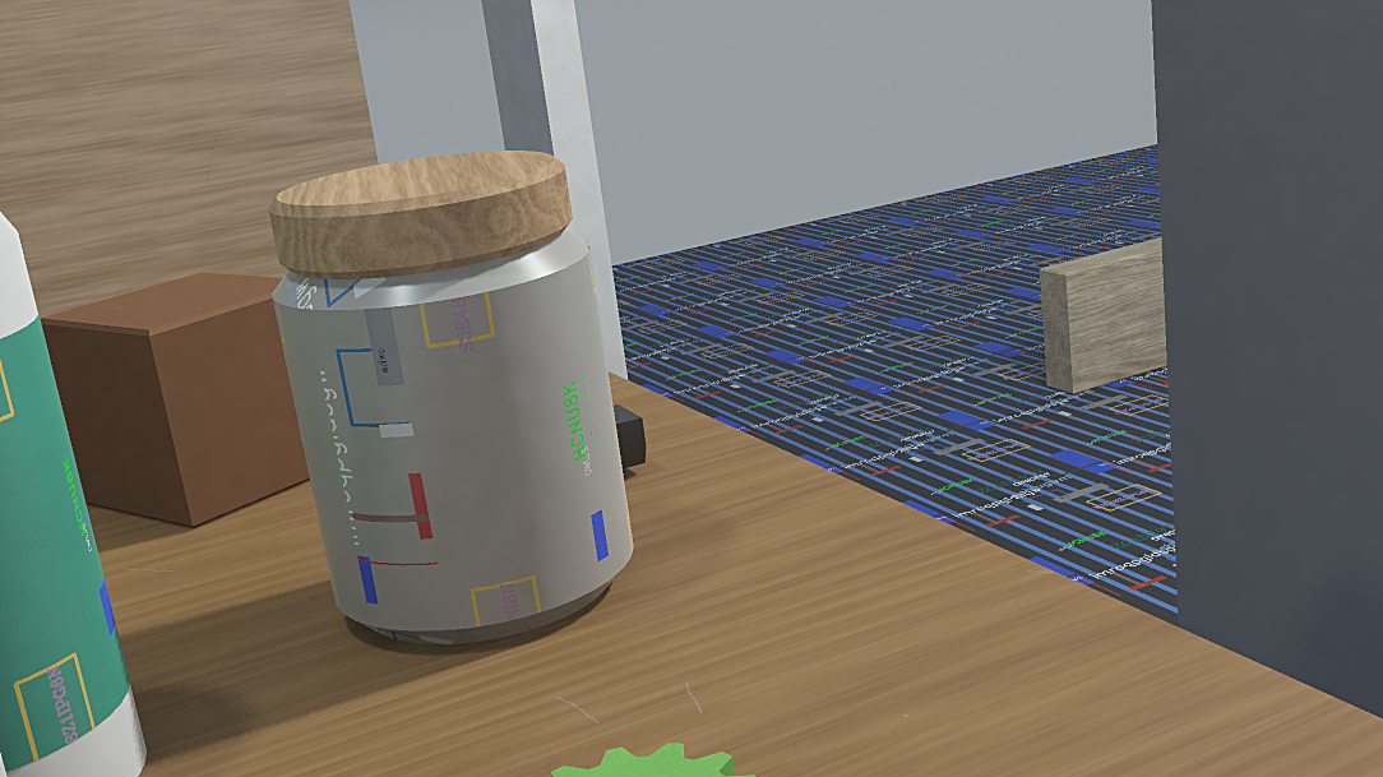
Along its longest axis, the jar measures 0.104 metres.
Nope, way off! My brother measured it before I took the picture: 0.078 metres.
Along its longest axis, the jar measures 0.078 metres.
